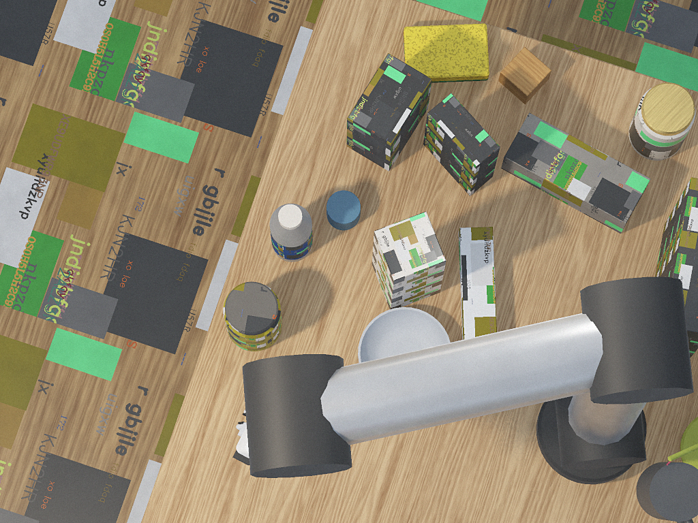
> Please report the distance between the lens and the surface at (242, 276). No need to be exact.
3.7 meters.
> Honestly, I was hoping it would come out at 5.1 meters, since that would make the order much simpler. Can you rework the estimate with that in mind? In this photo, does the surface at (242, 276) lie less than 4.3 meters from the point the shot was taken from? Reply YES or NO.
YES.
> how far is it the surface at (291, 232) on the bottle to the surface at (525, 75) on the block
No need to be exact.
0.4 meters.
